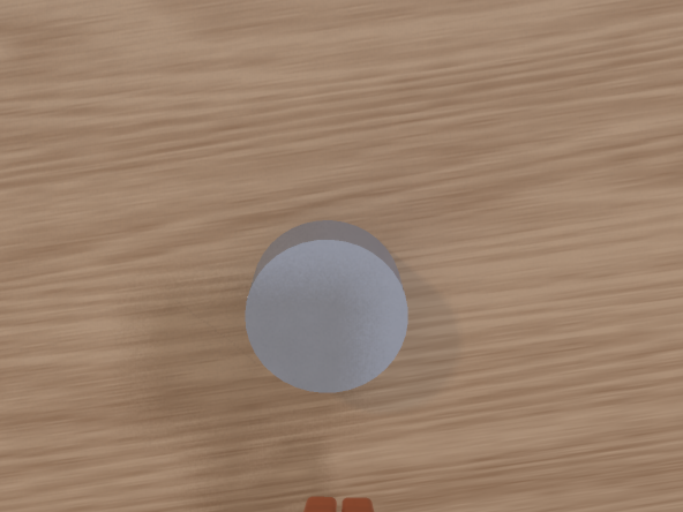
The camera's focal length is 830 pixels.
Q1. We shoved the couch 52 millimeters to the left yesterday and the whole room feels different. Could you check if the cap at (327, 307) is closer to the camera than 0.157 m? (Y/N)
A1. N

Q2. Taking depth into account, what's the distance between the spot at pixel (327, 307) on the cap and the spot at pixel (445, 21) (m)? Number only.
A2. 0.072

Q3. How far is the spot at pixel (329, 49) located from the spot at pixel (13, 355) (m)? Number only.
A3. 0.113

